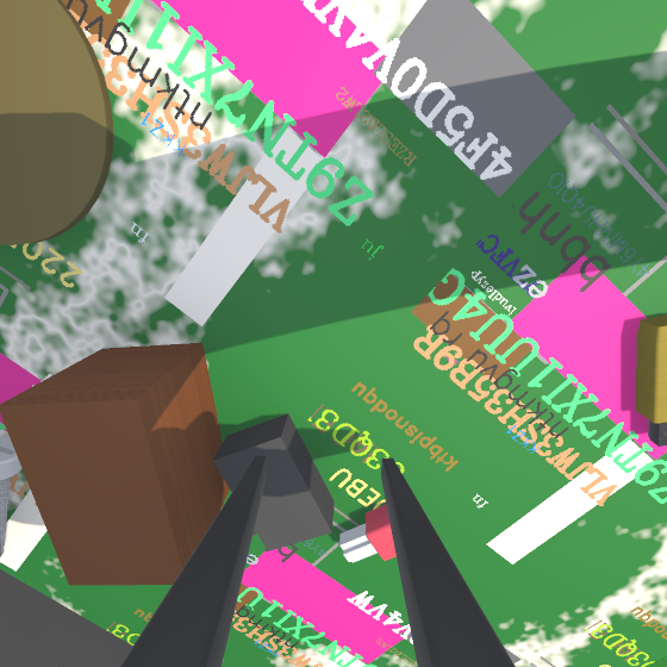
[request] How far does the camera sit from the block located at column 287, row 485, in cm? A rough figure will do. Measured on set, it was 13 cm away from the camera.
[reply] 13 cm
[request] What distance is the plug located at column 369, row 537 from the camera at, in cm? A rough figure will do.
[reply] 14 cm
